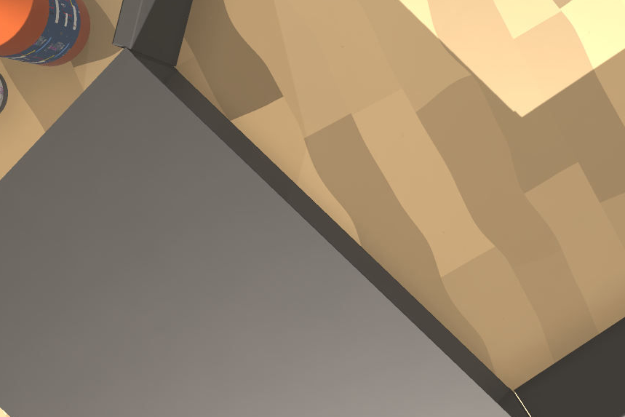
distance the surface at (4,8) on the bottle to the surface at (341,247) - 0.377 m
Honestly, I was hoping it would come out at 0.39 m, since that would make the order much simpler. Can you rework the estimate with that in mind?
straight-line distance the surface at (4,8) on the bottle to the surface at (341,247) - 0.377 m
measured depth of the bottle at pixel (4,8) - 0.869 m
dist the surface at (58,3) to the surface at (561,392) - 0.529 m
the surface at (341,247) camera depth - 1.085 m
